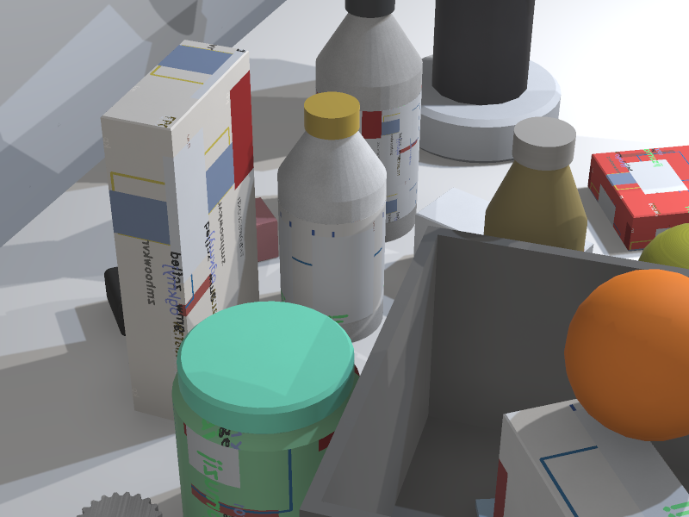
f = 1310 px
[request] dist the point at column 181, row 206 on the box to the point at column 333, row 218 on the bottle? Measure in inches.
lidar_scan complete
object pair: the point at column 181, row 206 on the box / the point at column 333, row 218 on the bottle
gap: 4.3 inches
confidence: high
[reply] 4.3 inches.
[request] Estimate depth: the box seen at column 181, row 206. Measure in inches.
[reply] ~24.3 inches.
